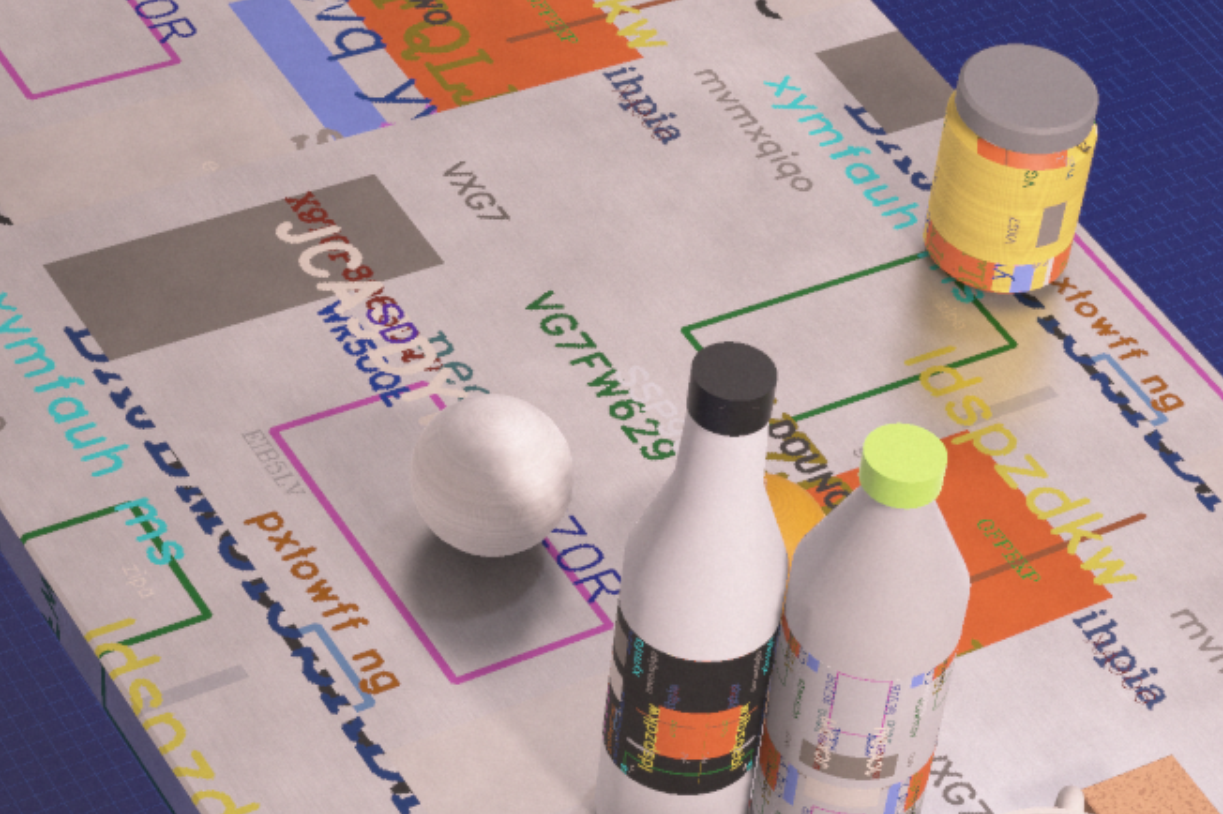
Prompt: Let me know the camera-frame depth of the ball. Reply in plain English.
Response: I'd say 1.42 m.

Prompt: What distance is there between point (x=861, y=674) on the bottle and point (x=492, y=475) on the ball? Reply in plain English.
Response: 0.22 m

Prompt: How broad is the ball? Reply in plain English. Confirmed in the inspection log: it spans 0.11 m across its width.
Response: From what you told me, 0.11 m.

